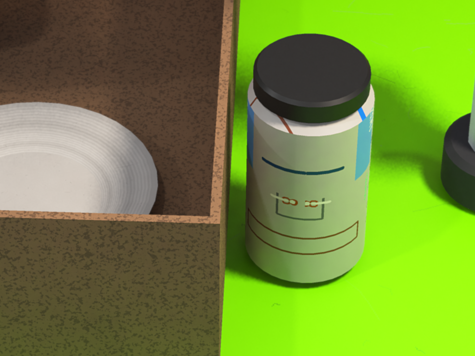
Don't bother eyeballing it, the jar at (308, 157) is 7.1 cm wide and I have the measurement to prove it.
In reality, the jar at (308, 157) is 7.1 cm wide.
